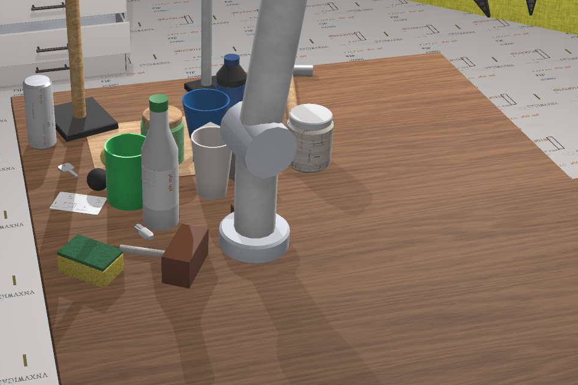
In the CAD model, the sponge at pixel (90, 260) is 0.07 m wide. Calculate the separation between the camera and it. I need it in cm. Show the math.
True span = 7.0 cm, as given
Edge pixels: (83, 280), (97, 241)
Span in pixels = sqrt((97 - 83)^2 + (280 - 241)^2) = 41 px
Focal length: about 1010 px
Depth = focal length * true span / span in pixels = 1010 * 7.0 / 41 = 172.4 cm
